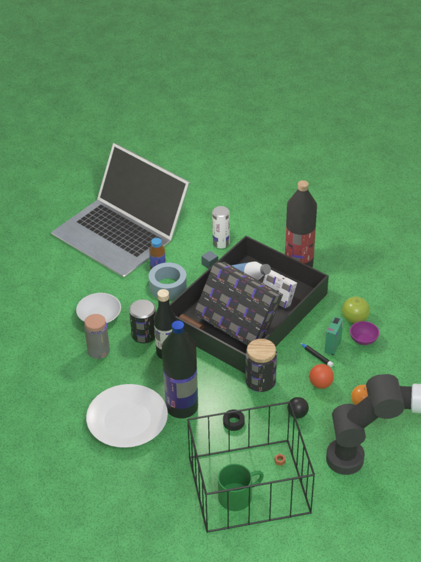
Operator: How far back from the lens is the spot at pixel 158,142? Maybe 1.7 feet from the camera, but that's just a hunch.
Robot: 12.5 feet
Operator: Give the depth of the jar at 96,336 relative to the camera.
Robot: 9.9 feet
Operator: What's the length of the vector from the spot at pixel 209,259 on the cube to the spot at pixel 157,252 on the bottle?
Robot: 0.5 feet
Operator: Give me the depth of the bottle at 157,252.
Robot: 10.8 feet
